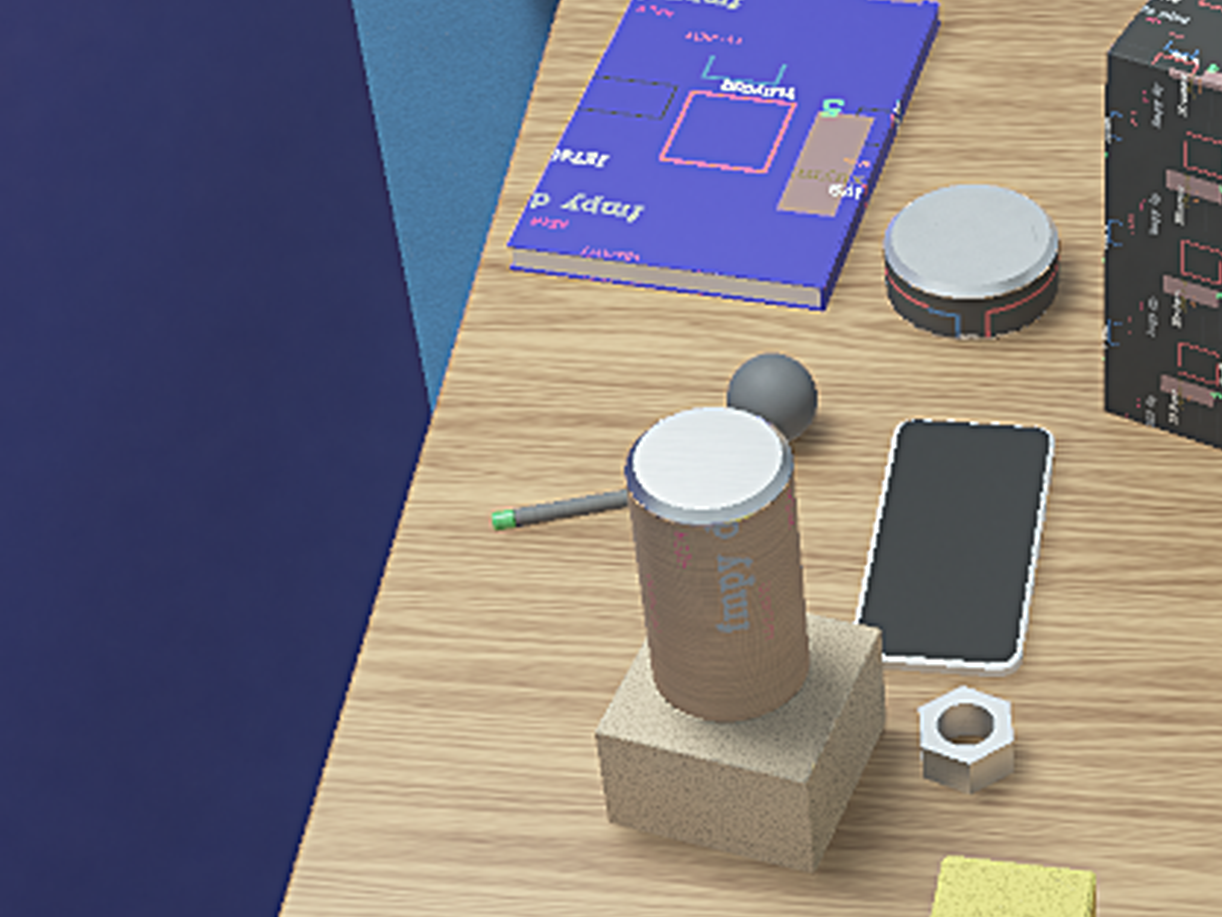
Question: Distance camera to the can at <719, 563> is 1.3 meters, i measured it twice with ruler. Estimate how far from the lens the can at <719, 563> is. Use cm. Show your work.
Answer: Depth = 130.0 cm (your figure)
No estimate is needed, so the answer is 130.0 cm.
